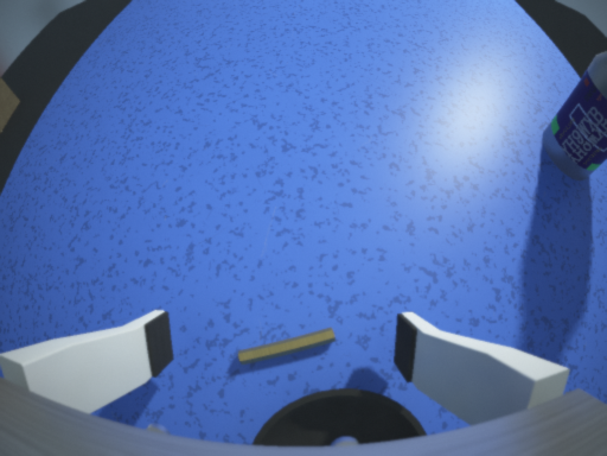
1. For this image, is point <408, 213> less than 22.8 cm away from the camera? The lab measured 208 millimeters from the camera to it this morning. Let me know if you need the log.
Yes.
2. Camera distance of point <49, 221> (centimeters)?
22.2
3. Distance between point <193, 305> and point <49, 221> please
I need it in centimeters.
18.6
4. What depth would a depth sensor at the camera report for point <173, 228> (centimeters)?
21.2
